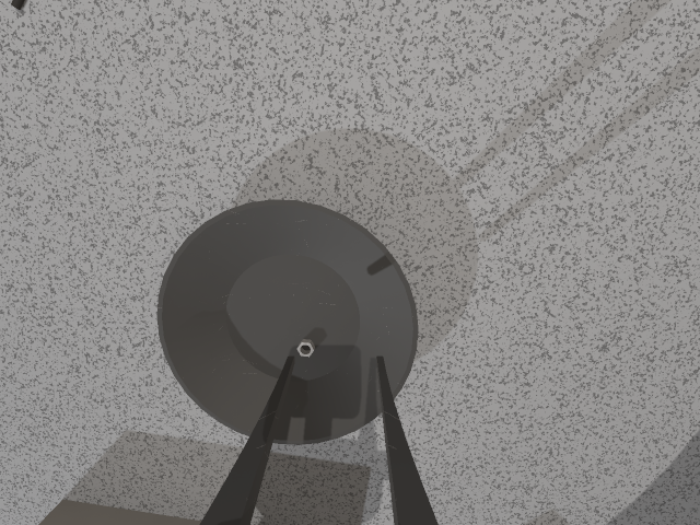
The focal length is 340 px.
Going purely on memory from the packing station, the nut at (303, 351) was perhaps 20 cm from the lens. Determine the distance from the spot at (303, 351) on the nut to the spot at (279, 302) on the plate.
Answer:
3.6 cm.
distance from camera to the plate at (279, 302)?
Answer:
21.5 cm.
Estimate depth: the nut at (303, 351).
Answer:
22 cm.
